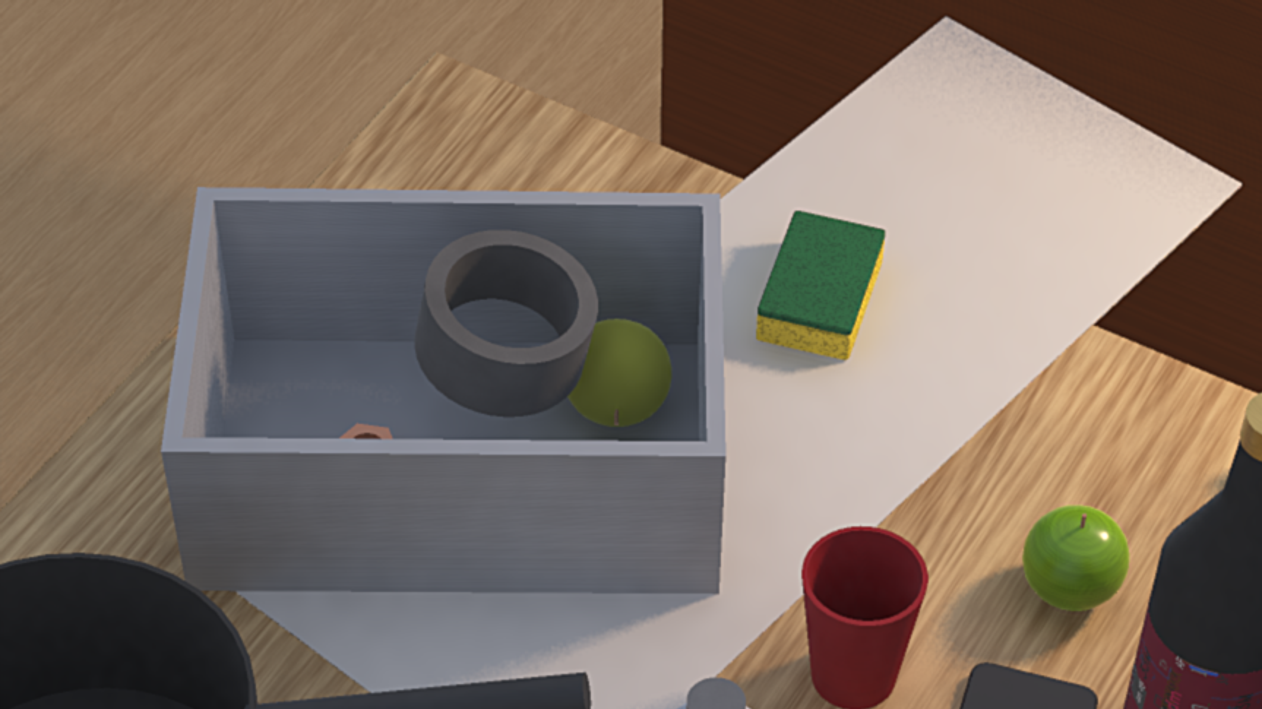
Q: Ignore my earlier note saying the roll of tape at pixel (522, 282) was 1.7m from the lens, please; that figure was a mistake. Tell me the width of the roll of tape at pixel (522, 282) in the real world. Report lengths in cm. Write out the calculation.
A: Distance ~ 160.5 cm
Edges: (421, 302), (589, 344)
Apparent span = sqrt((589 - 421)**2 + (344 - 302)**2) = 173 px
Focal length ~ 2880 px
Physical span = distance * apparent span / focal length = 160.5 * 173 / 2880 = 9.6 cm
